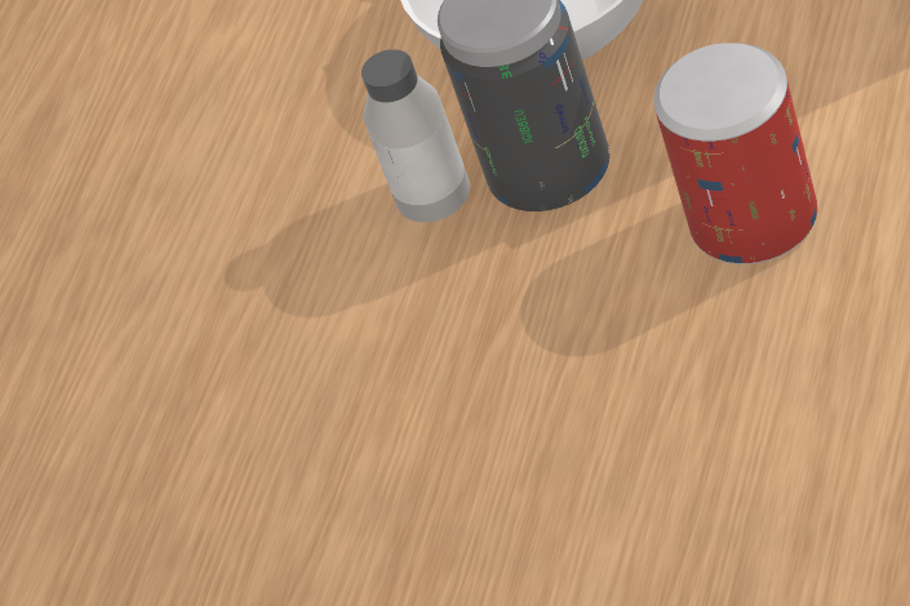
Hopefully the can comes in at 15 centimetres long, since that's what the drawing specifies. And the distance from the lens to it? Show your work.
True size ≈ 12.6 cm
Endpoints: (708, 45), (762, 260)
Size in the image = √((762 − 708)² + (260 − 45)²) = 222 px
Focal length ≈ 3020 px
Distance from the camera = focal length × true size / size in the image = 3020 × 12.6 / 222 = 171.4 cm
